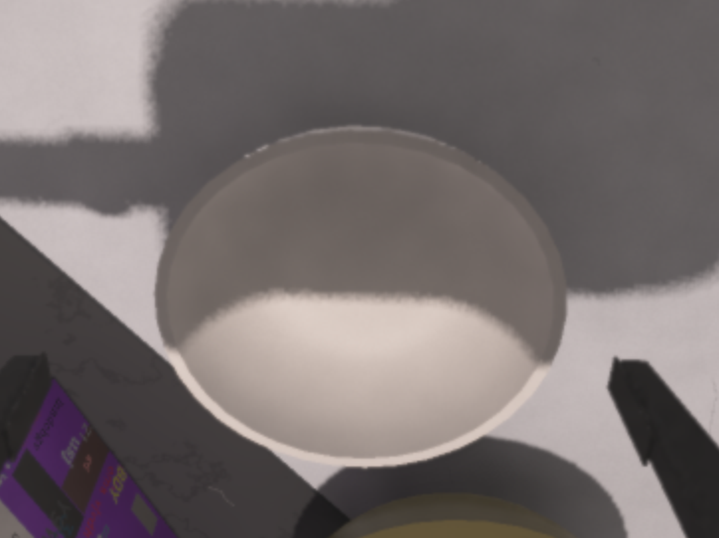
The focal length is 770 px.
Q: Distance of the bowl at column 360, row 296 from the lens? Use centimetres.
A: Looks like 20.8 centimetres.
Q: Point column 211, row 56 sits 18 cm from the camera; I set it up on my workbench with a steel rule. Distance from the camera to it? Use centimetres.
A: That's given as 18 centimetres.
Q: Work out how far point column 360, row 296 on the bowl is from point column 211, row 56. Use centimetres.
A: I get 7.6 centimetres.
